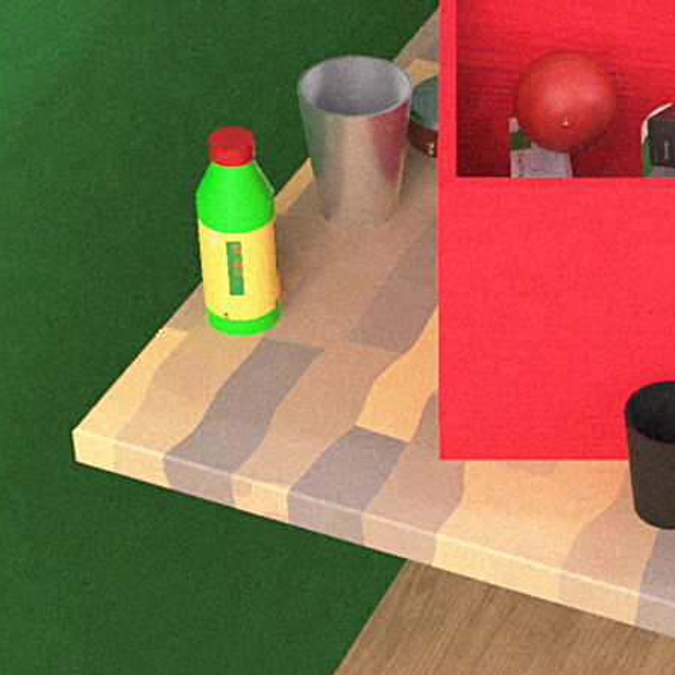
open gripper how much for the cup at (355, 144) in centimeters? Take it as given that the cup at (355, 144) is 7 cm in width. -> 7
